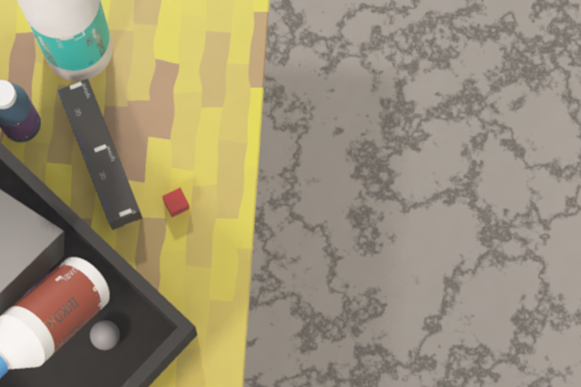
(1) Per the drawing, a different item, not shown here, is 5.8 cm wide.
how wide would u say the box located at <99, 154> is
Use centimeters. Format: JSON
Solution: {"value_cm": 4}
